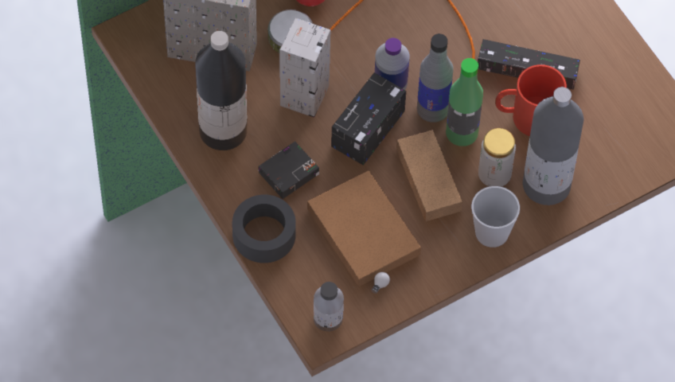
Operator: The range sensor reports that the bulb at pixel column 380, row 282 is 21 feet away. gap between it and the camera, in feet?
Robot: 21 feet
